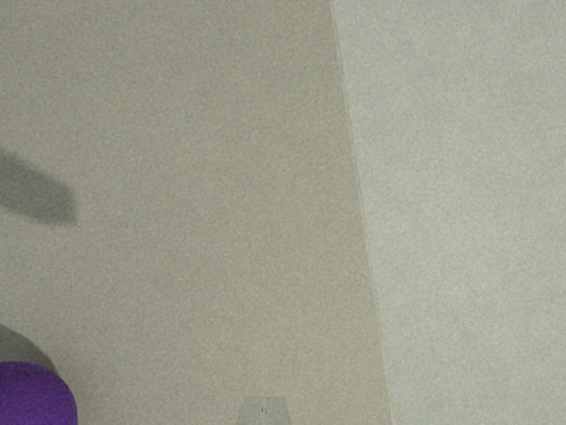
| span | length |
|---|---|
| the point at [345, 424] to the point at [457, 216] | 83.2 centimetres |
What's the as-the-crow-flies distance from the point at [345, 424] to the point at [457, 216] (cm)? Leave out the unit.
83.2
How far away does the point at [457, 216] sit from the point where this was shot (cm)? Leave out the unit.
93.4
